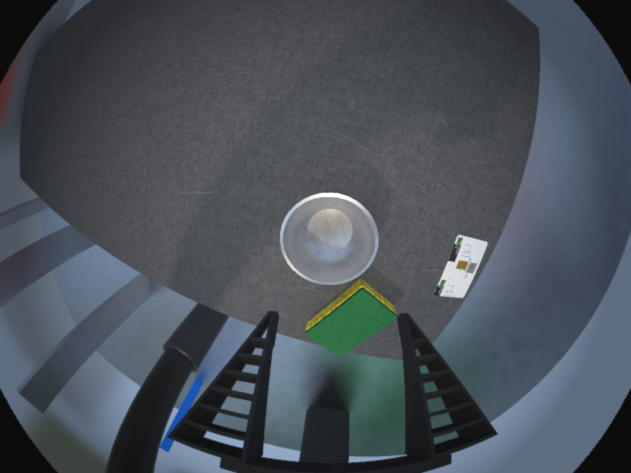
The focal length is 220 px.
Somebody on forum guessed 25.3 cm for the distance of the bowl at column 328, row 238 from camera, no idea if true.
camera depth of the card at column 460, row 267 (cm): 23.2
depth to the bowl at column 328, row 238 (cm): 23.2
